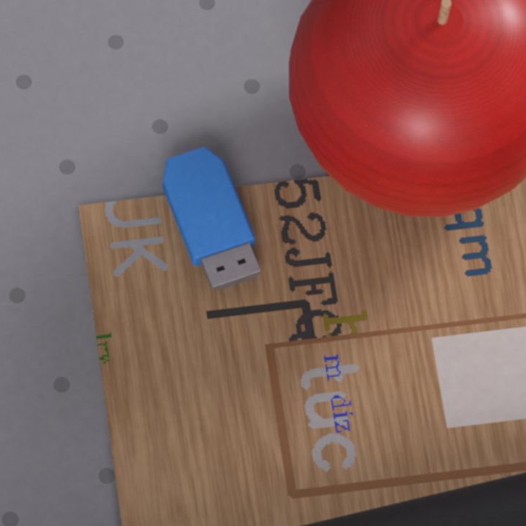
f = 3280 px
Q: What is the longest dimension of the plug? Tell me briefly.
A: 1.6 in, roughly.
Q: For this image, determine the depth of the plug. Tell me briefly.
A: About 35.3 in.
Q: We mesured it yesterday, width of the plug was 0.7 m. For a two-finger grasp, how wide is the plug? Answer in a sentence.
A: Roughly 0.7 in. The 0.7 m figure must have the wrong number or unit.
